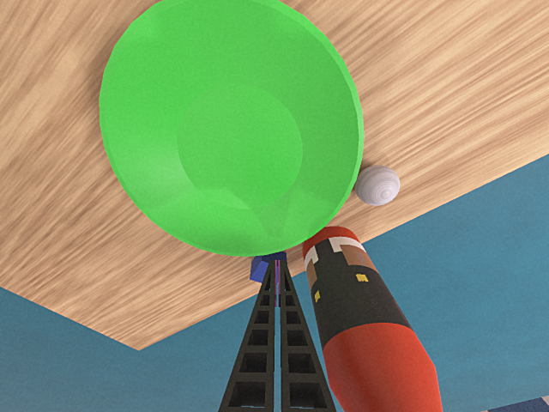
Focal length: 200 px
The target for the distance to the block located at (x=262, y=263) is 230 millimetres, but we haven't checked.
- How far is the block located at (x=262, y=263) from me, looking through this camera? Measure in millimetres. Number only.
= 165
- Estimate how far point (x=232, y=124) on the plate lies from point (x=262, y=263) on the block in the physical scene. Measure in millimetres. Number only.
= 110
